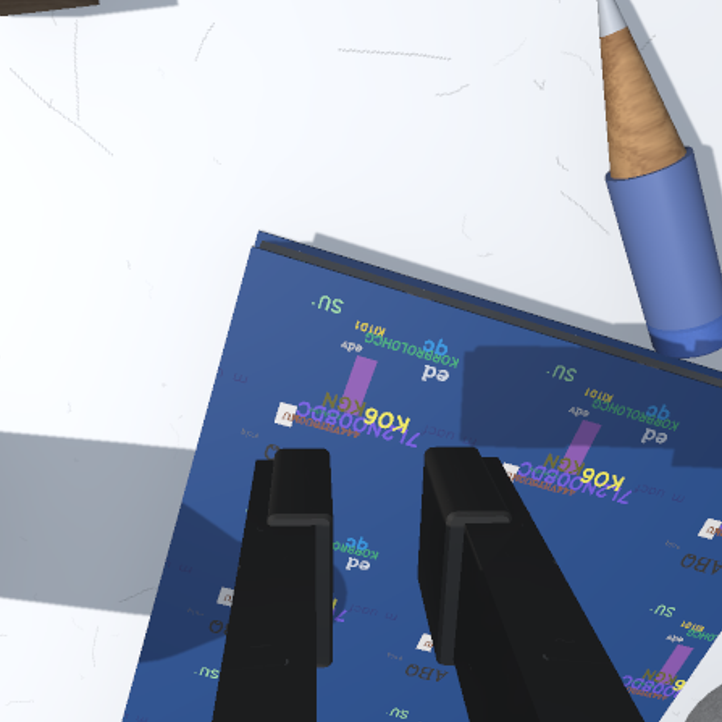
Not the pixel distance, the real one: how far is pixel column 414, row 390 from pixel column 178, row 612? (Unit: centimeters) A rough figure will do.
9
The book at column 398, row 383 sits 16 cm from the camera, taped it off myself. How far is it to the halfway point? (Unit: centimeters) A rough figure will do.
8
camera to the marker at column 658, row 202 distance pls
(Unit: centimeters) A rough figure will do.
15
